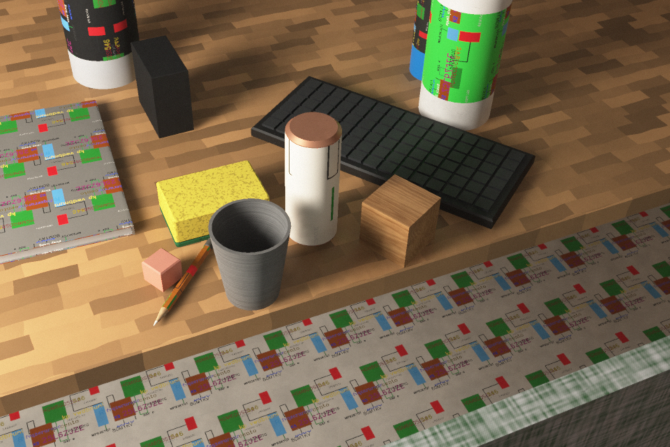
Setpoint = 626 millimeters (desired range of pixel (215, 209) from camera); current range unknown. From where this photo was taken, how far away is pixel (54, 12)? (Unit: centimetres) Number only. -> 117.5
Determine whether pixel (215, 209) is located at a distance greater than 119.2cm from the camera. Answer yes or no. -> No.
